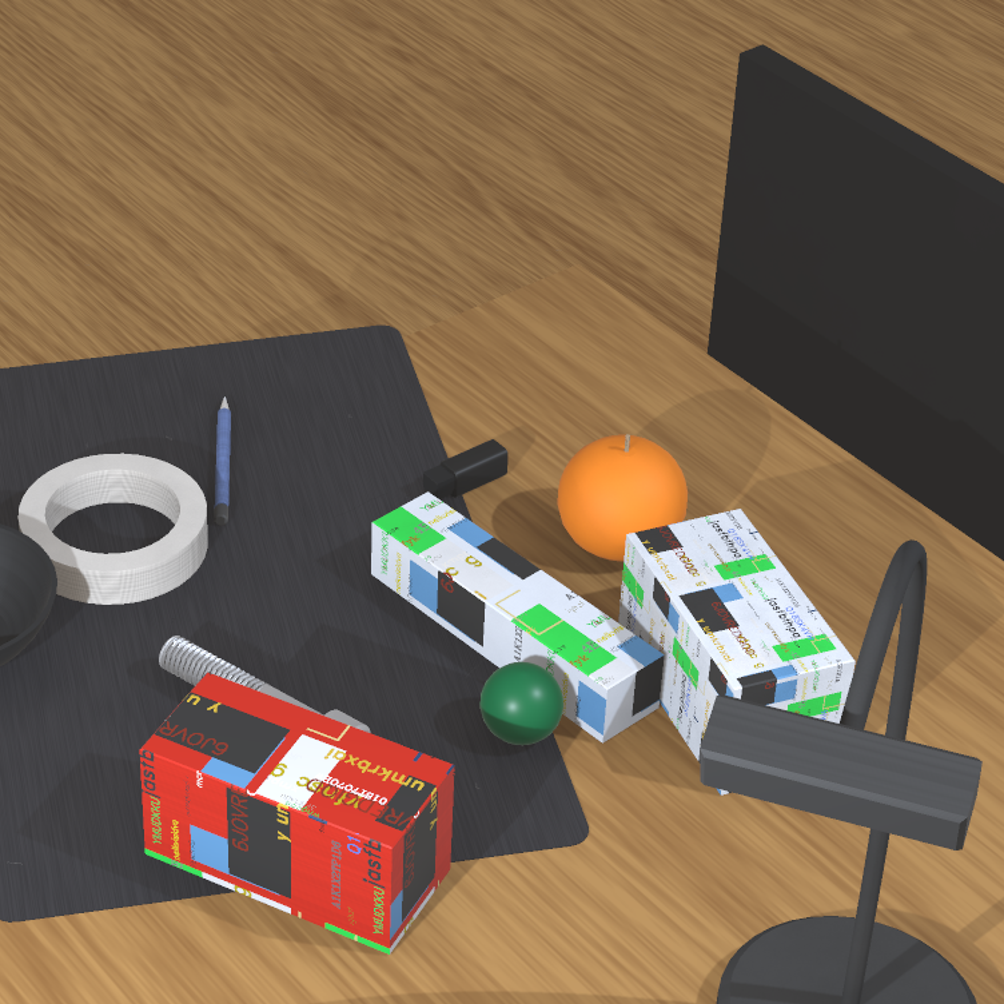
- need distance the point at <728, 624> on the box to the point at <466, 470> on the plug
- 0.24 m.
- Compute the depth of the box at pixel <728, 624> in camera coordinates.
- 1.4 m.
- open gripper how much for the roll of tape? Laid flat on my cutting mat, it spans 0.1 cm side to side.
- About 0.1 m, going by the photo. Is 0.1 cm a typo?
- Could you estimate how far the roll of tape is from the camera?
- 1.6 m.
